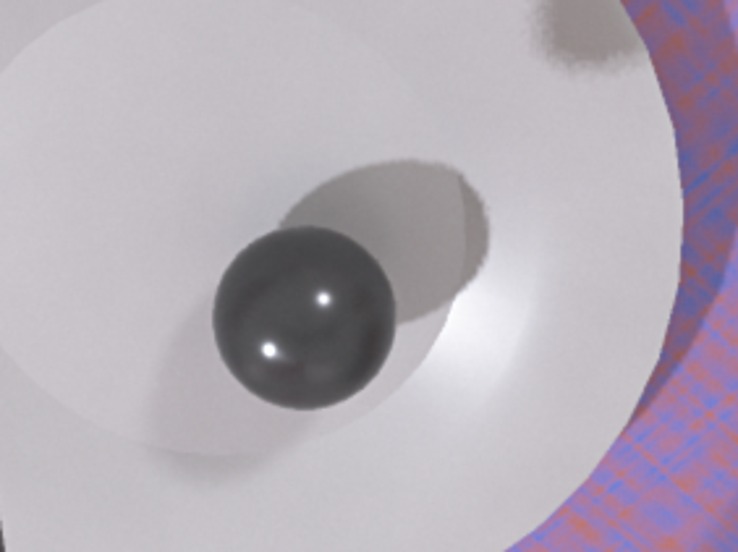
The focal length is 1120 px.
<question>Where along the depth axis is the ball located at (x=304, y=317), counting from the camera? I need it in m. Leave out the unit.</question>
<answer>0.222</answer>
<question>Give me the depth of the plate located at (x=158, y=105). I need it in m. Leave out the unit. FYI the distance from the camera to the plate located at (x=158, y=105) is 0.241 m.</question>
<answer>0.241</answer>
